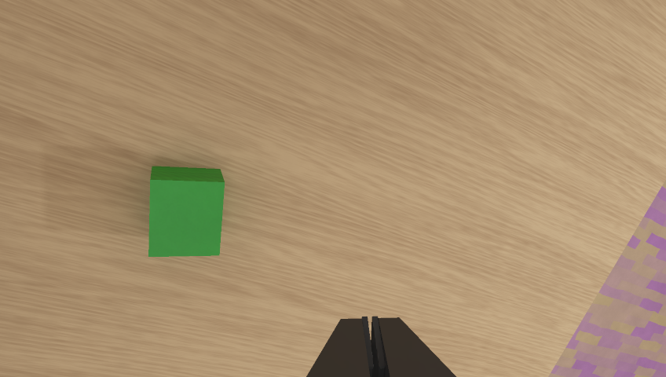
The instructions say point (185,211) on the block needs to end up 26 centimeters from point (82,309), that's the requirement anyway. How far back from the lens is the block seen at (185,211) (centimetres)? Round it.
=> About 20 centimeters.
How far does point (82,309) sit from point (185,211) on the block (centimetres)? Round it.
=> Straight line: 8 centimeters.
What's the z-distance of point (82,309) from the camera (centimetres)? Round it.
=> Roughly 23 centimeters.
